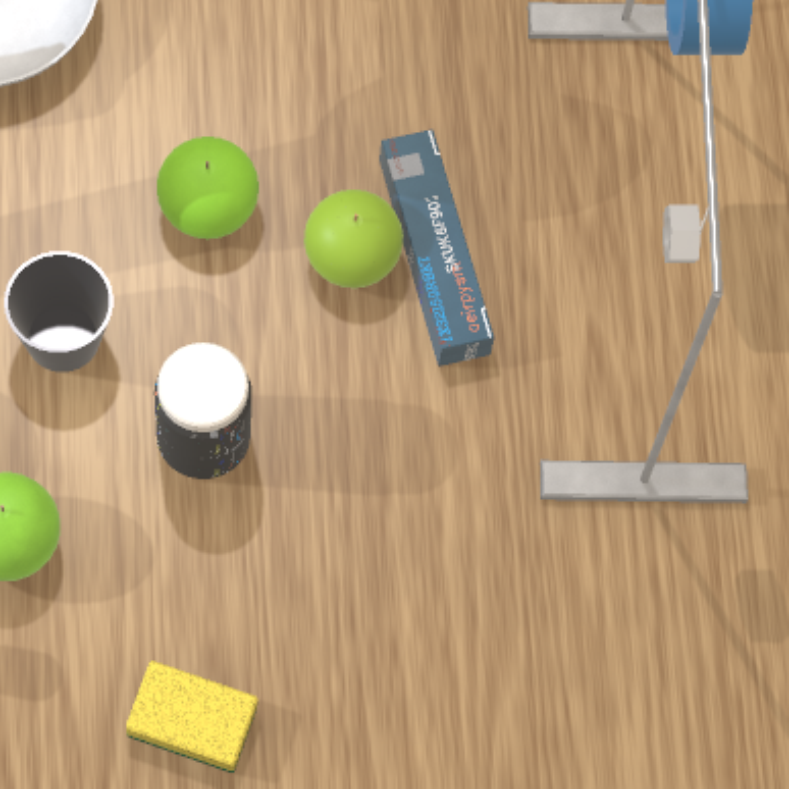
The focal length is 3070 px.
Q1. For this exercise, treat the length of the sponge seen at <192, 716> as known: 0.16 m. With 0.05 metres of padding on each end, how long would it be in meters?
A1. 0.26 metres.

